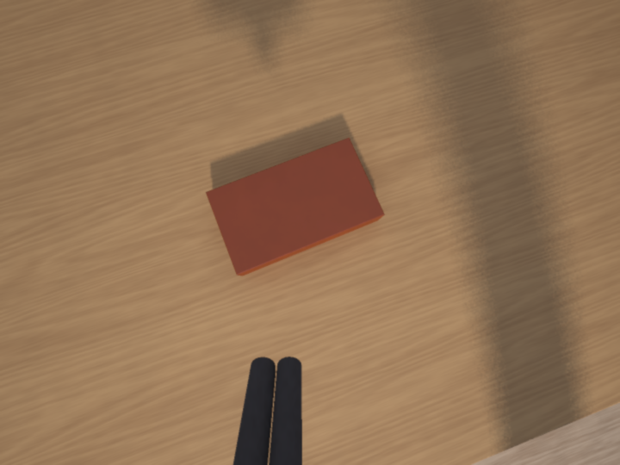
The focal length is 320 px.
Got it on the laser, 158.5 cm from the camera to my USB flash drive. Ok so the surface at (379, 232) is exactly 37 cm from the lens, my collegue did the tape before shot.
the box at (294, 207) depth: 33.8 cm
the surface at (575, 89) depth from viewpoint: 40.7 cm
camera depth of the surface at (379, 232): 37 cm
